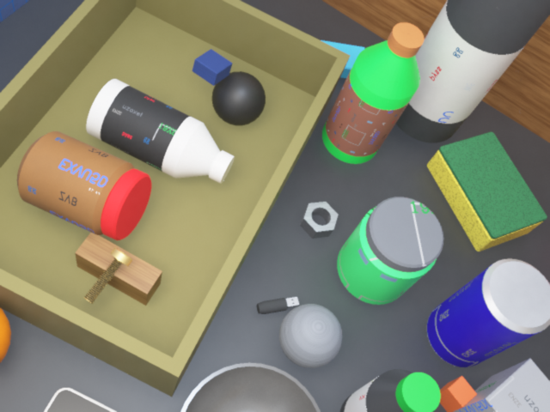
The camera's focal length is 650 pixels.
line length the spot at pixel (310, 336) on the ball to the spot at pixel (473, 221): 24 centimeters
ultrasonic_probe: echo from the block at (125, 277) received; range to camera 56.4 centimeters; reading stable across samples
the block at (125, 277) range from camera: 56.4 centimeters
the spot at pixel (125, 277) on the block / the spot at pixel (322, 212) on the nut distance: 21.4 centimeters
